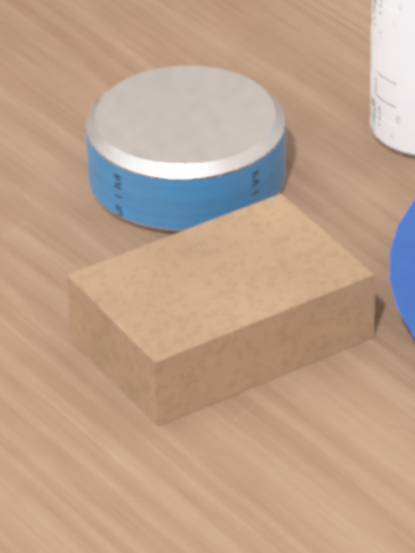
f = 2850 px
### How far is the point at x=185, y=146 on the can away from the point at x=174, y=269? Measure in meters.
0.083 m.

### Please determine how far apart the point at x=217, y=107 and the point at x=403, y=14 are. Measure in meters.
0.089 m.

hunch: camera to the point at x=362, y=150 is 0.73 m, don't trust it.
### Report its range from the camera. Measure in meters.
1.248 m.

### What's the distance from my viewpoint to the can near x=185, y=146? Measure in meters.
1.19 m.

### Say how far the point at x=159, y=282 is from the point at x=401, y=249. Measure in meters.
0.108 m.

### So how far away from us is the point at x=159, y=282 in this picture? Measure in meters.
1.119 m.

